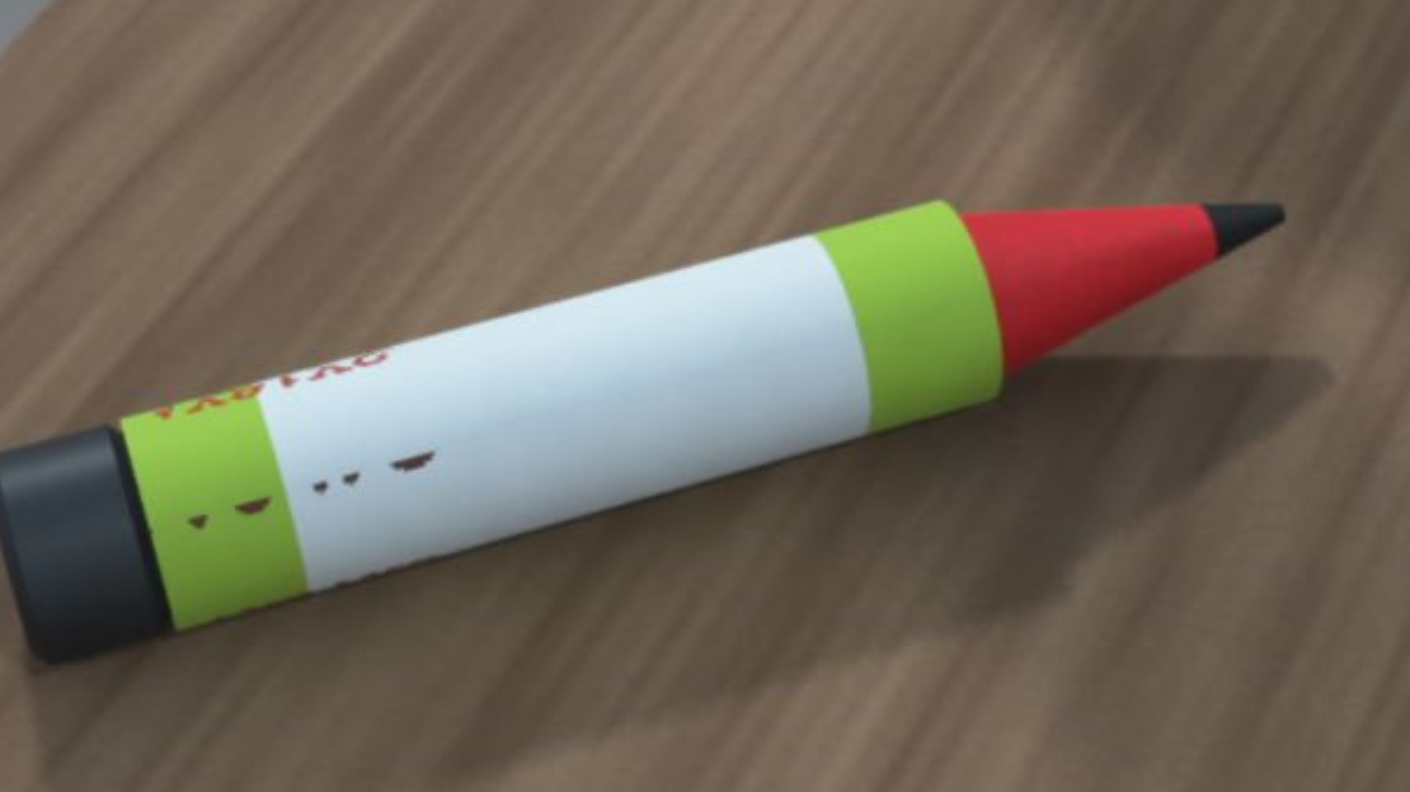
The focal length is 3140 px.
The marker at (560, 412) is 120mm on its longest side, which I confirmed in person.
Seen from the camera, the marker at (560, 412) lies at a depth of 270mm.
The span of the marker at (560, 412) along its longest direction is 120mm.
